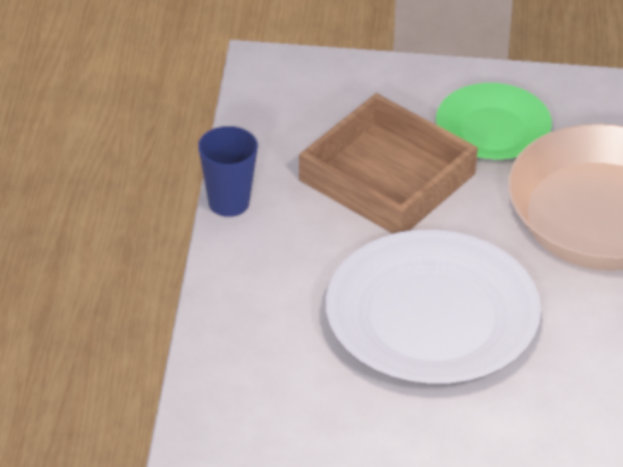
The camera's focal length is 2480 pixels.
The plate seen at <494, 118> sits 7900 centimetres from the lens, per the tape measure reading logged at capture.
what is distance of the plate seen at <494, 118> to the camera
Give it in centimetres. That 7900 centimetres doesn't fit this picture. I'd estimate 316 centimetres.
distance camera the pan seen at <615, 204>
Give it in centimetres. approximately 305 centimetres
